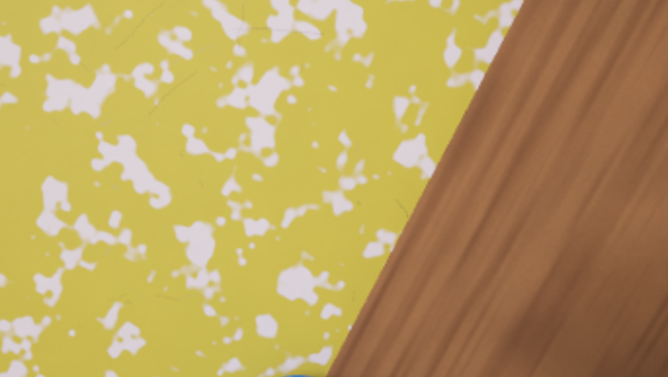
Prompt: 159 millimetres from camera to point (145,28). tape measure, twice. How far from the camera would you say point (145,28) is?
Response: That's 159 millimetres.

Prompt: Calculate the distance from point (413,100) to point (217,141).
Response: I get 43 millimetres.

